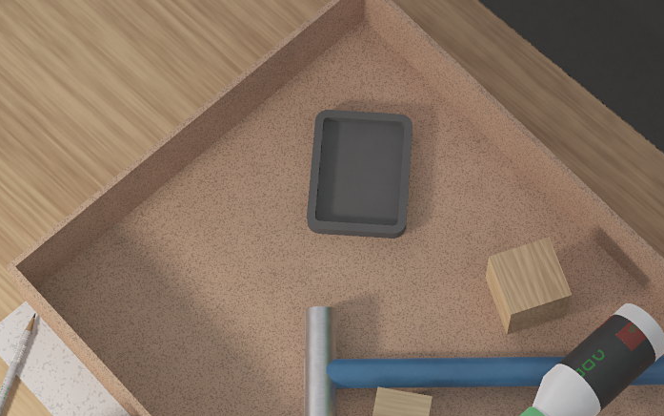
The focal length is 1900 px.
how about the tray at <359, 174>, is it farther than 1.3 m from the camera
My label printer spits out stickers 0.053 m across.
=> Yep.
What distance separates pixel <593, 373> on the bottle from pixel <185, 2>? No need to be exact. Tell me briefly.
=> About 0.5 m apart.
